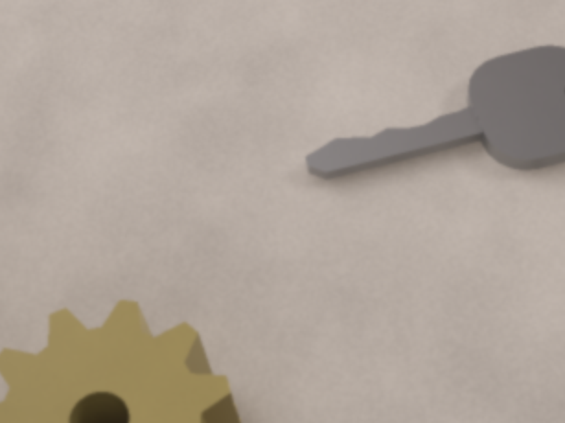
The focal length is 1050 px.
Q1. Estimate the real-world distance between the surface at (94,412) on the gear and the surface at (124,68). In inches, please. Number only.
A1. 3.2

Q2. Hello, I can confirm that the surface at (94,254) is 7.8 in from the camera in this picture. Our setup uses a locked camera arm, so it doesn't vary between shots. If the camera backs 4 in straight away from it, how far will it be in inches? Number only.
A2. 11.8

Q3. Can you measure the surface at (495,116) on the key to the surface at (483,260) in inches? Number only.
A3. 1.2

